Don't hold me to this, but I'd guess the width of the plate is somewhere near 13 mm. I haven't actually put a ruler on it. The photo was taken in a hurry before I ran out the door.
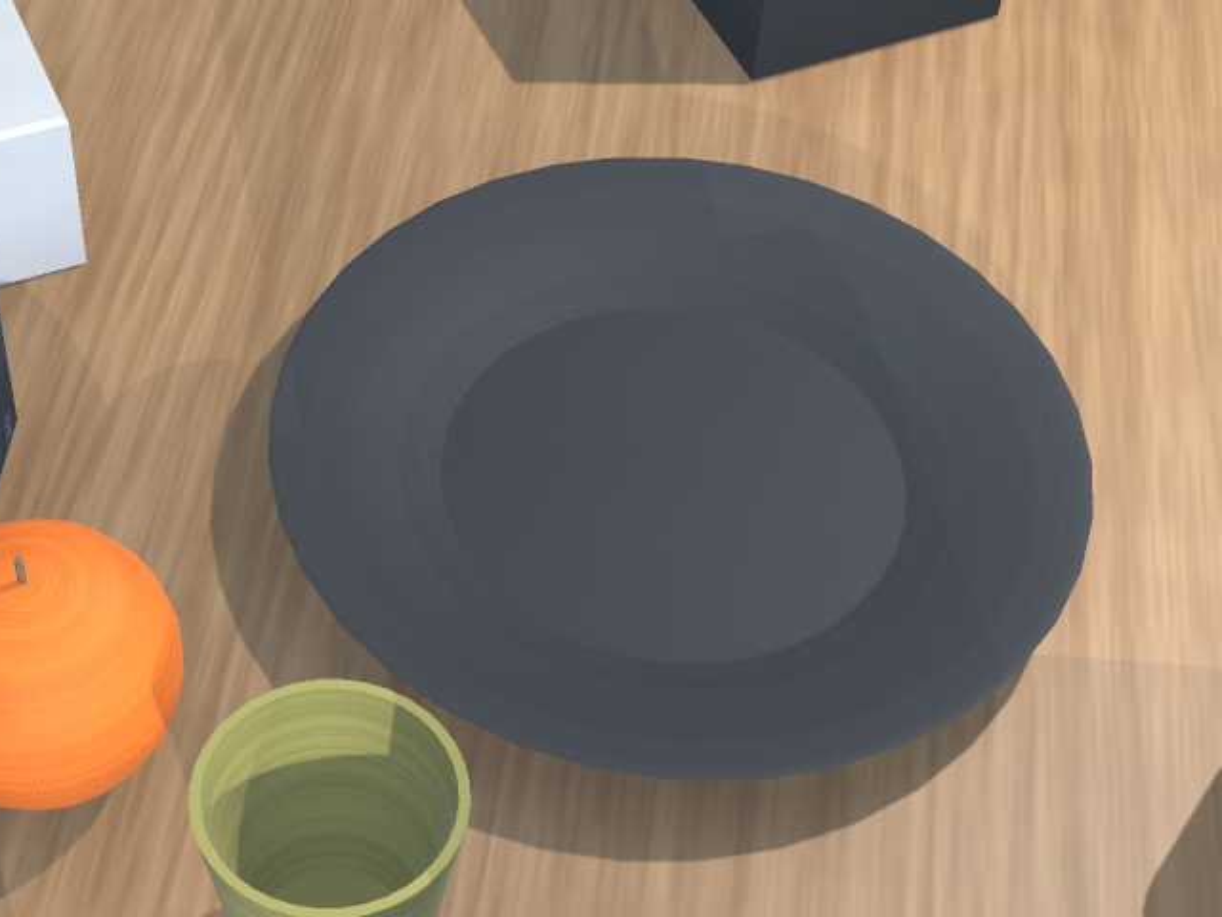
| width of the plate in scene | 261 mm. |
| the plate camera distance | 789 mm. |
